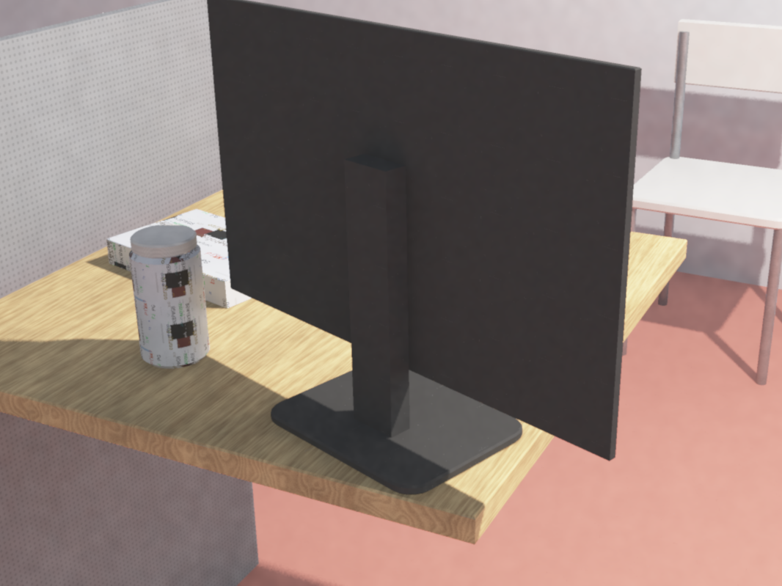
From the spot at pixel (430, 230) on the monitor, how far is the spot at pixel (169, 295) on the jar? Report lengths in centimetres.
35.5 centimeters
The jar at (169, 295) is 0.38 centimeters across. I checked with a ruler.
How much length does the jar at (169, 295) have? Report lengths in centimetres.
15.9 centimeters
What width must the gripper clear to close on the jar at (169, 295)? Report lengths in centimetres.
0.38 centimeters can't be right. It looks like about 7.5 centimeters.
